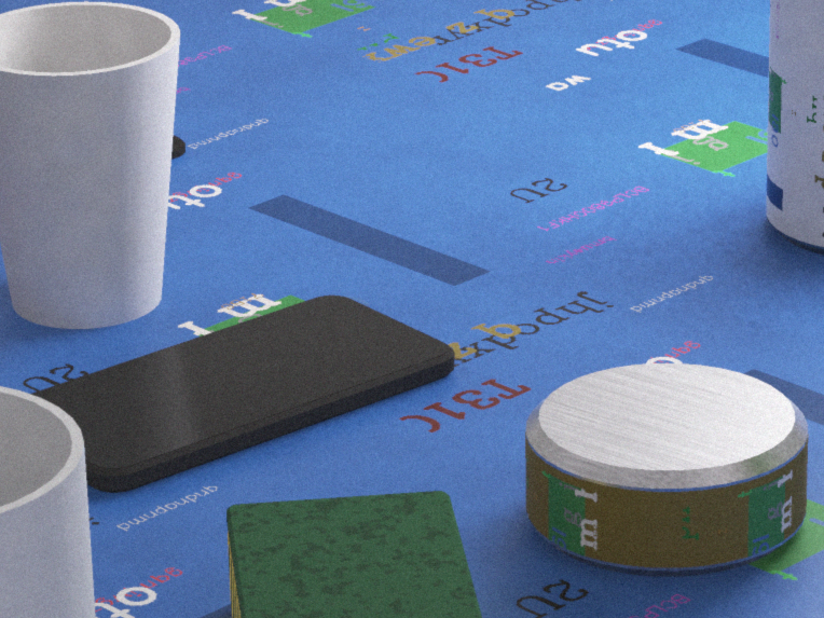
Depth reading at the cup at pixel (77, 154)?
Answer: 132 cm from the camera.
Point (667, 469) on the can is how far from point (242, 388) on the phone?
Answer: I get 18.1 cm.
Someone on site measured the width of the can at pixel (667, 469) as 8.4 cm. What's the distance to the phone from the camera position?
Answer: That's 128.7 cm.
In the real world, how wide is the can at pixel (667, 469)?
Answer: 8.4 cm
